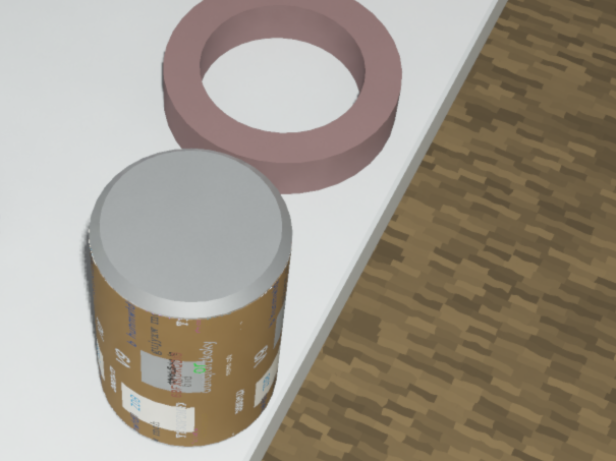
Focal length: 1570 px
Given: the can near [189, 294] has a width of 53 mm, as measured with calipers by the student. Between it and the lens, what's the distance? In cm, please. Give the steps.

Actual span ≈ 5.3 cm (as stated)
Edges: (94, 298), (285, 298)
Apparent span = 285 - 94 = 191 px
Depth = focal length · actual span / apparent span = 1570 · 5.3 / 191 = 43.6 cm
